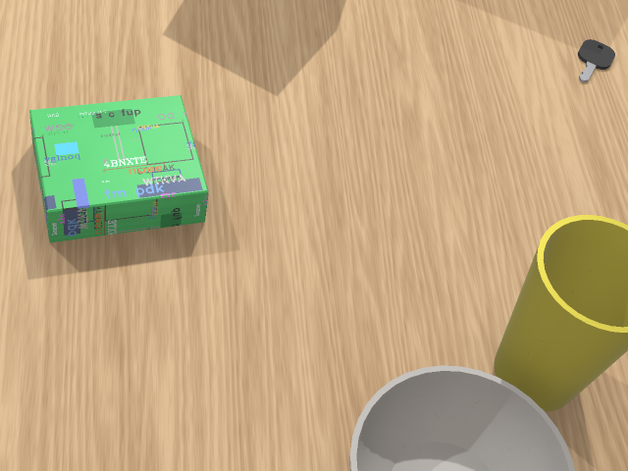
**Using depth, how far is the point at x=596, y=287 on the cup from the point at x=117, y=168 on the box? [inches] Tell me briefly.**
About 10.4 in.

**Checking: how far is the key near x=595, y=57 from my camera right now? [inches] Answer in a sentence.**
I'd estimate 28.2 in.

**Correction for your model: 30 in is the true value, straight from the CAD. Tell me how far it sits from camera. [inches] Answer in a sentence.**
The camera is 30 in from the key near x=595, y=57.

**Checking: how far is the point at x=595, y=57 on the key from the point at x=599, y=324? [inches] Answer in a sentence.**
It comes to 13.1 in.

